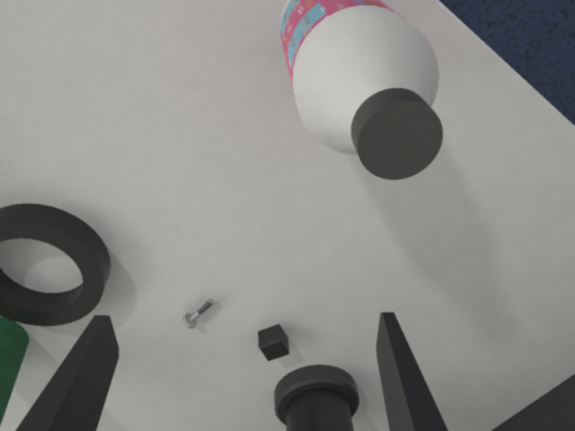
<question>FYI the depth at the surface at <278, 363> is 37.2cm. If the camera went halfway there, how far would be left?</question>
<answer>18.6cm</answer>
